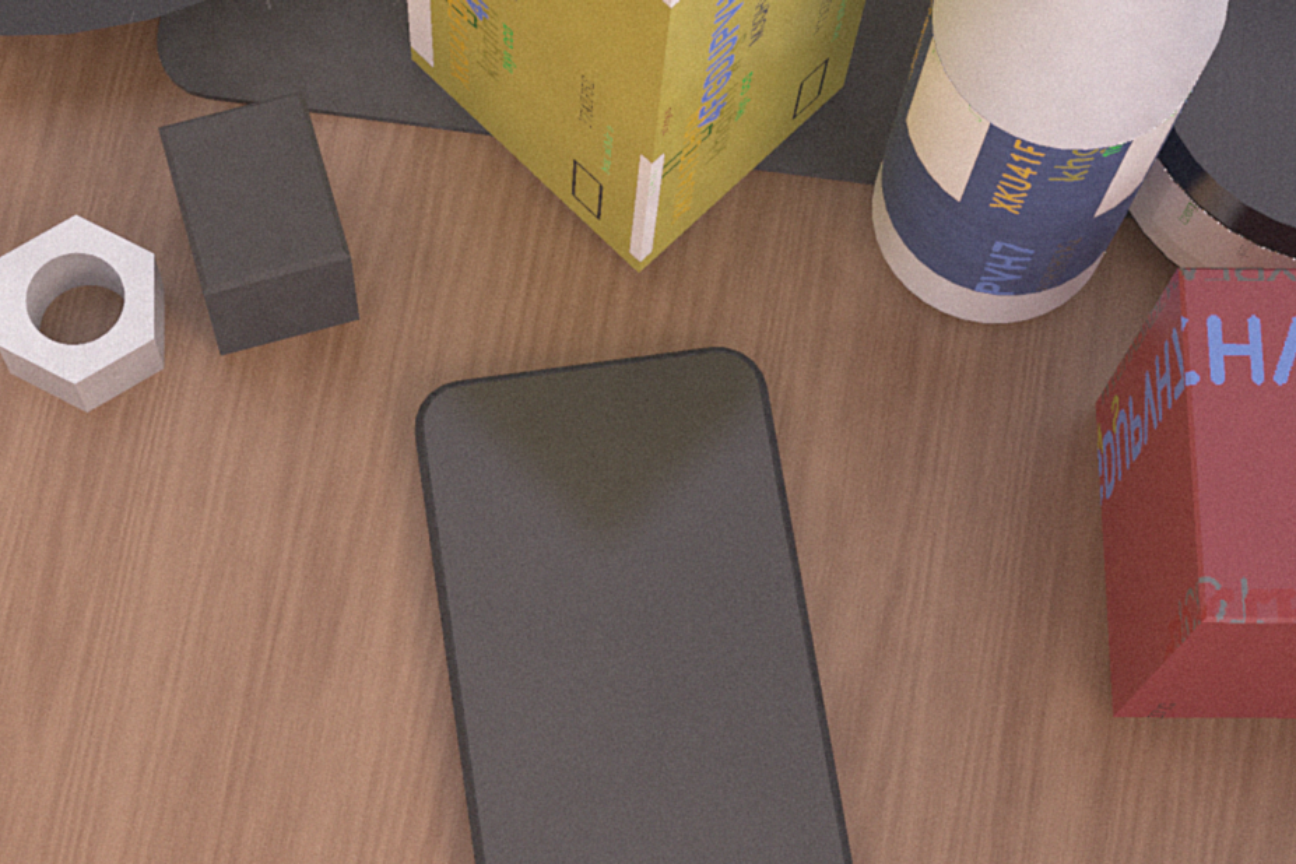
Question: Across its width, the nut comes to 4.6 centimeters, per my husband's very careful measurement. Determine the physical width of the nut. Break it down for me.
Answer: True span = 4.6 cm, as given
No estimate is needed, so the answer is 4.6 cm.
